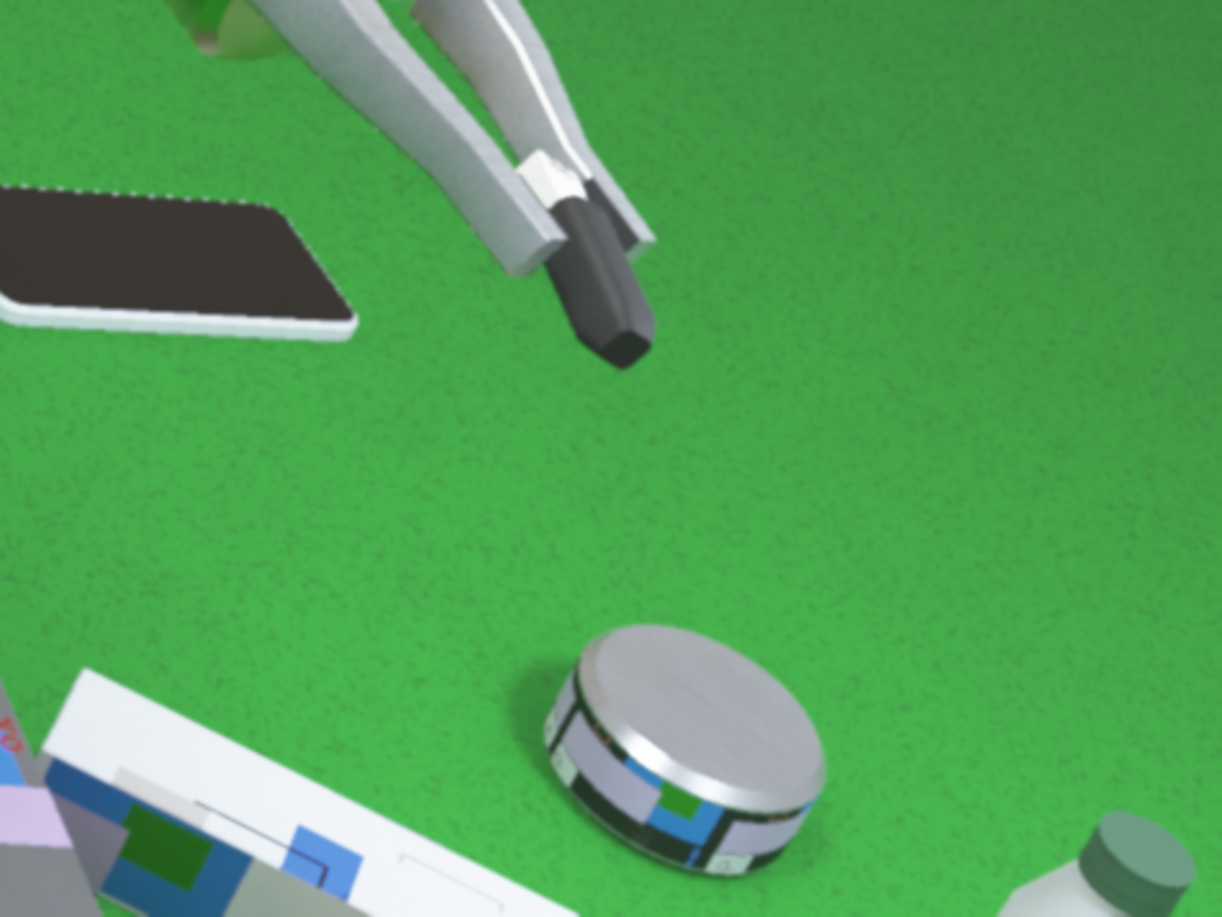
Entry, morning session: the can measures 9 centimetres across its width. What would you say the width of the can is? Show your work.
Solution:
Real size = 9.0 cm, as given
There's nothing to calculate: the width is 9.0 cm.
